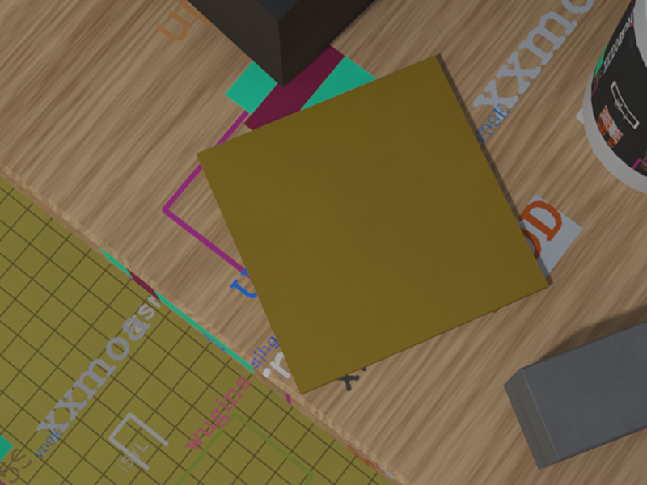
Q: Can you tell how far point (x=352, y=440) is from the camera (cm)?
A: Looks like 42.1 centimetres.
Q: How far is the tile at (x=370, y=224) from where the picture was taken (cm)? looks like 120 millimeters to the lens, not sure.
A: Maybe 43.4 centimetres.
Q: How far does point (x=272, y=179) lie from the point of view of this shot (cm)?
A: Depth: 43.8 centimetres.
